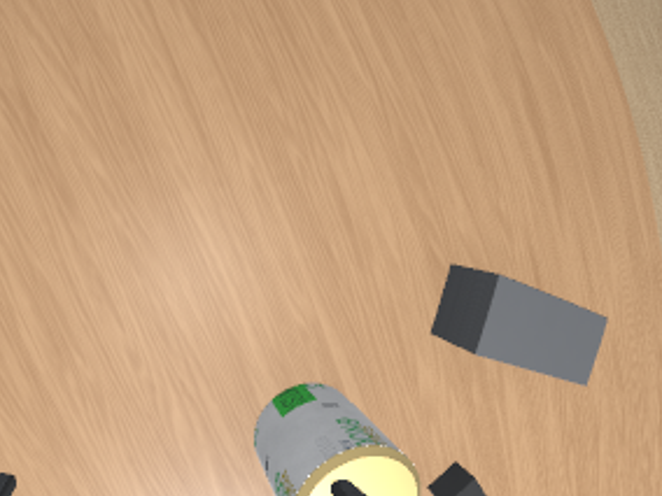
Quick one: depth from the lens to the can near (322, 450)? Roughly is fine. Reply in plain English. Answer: I'd say 10 inches.
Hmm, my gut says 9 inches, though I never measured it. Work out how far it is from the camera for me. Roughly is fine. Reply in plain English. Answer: Around 10 inches.
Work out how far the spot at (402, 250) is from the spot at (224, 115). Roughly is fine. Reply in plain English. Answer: About 6 inches.
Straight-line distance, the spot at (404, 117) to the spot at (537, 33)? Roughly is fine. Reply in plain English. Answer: Roughly 6 inches.
